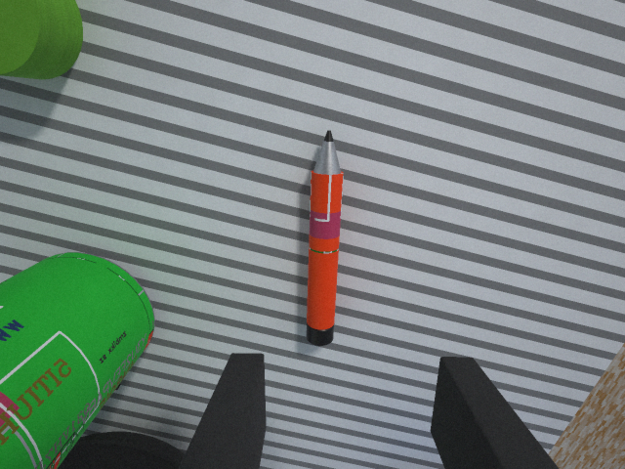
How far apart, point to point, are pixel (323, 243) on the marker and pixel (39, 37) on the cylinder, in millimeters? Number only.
139
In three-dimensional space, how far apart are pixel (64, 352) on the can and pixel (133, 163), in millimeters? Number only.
89
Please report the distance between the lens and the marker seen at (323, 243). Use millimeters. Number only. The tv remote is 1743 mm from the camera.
168
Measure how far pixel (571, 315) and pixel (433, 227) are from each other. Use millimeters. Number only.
97
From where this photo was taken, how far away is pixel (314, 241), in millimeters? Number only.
169
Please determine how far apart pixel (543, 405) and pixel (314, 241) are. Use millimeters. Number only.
182
